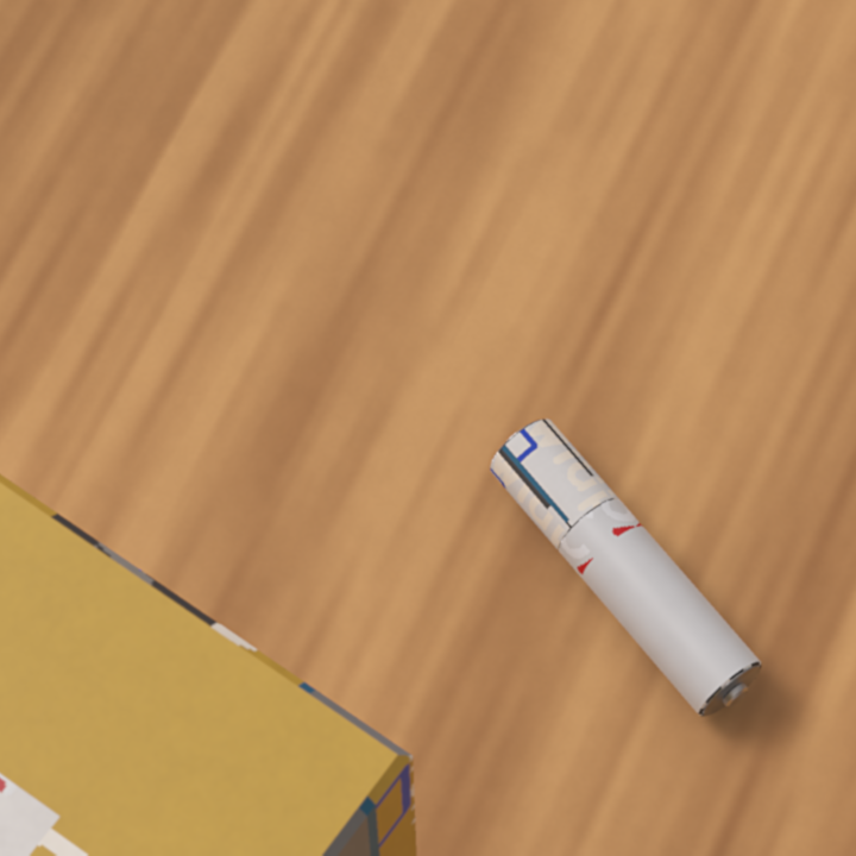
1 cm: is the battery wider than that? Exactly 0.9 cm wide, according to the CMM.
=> nope
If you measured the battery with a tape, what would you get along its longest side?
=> 4 cm.
